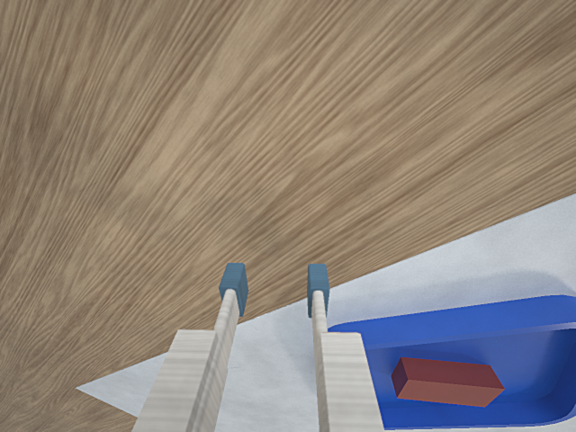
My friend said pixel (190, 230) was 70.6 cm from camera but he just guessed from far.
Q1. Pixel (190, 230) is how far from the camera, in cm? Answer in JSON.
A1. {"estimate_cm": 13.6}

